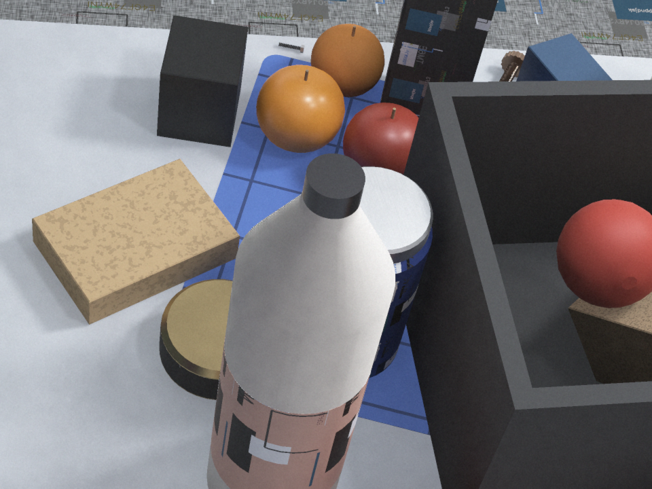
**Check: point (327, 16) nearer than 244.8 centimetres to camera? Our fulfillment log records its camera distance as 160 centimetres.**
Yes

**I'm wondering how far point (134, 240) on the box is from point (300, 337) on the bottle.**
I get 22.5 centimetres.

